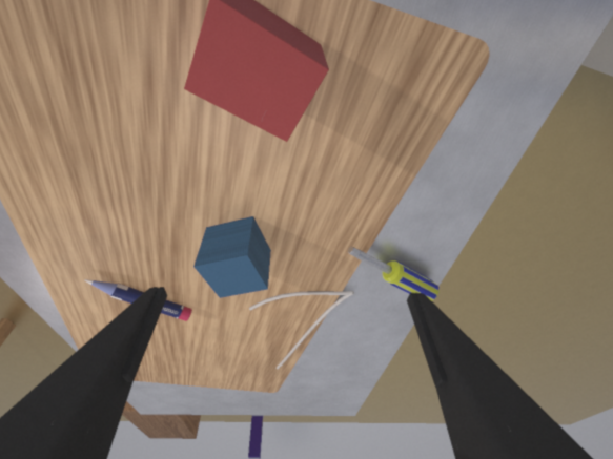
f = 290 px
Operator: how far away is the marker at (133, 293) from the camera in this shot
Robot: Approx. 363 mm.
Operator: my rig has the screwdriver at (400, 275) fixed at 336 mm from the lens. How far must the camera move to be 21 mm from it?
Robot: 315 mm.
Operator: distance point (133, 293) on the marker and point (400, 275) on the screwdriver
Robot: Approx. 331 mm.
